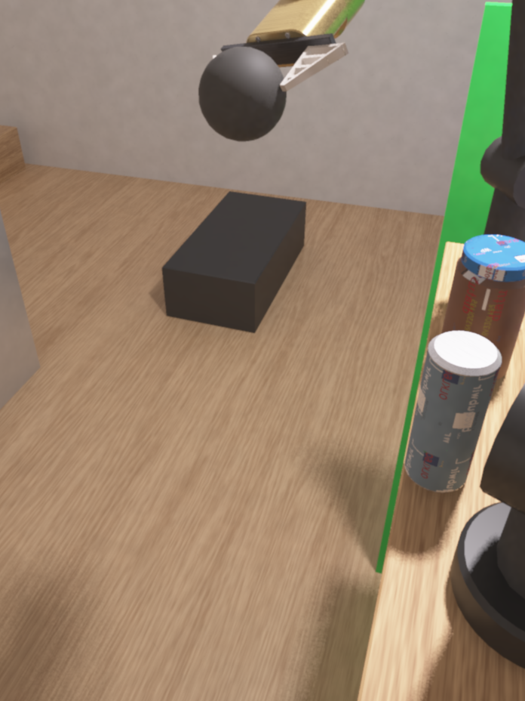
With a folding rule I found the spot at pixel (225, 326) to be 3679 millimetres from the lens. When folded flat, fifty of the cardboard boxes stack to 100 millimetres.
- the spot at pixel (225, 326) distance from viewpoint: 3679 millimetres
